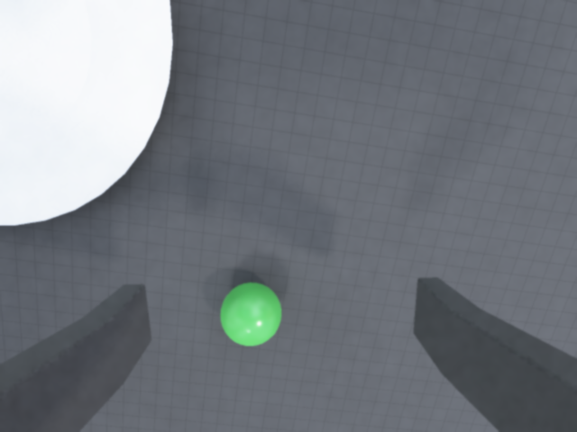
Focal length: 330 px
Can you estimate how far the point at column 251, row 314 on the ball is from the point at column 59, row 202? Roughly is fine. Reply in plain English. Measured in 3D, the distance from the point at column 251, row 314 on the ball to the point at column 59, row 202 is 10 cm.
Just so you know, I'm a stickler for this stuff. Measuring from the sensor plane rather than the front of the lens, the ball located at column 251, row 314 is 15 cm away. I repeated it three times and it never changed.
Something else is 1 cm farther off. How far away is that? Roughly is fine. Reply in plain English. That would be 16 cm.
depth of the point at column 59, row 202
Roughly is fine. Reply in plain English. The range from the camera to the point at column 59, row 202 is 15 cm.
